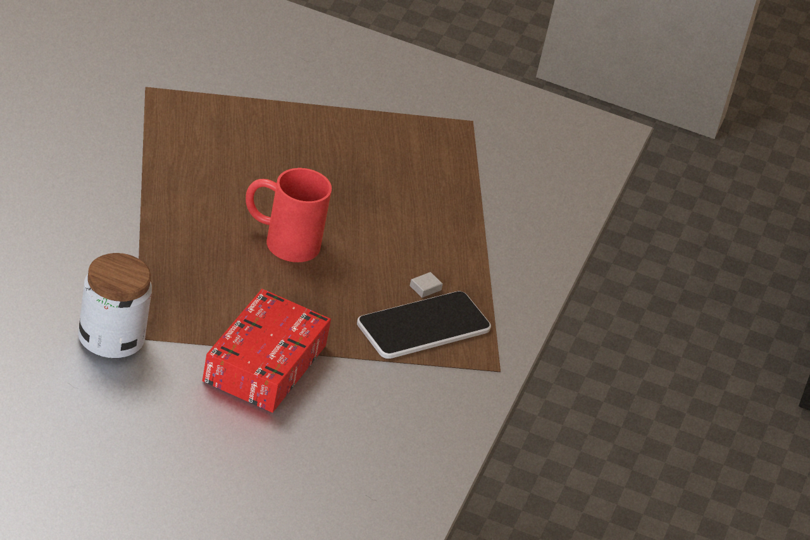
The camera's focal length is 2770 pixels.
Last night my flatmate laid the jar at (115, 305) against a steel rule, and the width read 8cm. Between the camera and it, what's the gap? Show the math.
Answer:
Physical span ≈ 8.0 cm (as stated)
Edge pixels: (81, 301), (149, 309)
Span in the image = √((149 − 81)² + (309 − 301)²) = 68 px
Distance = focal length × physical span / span in the image = 2770 × 8.0 / 68 = 325.9 cm
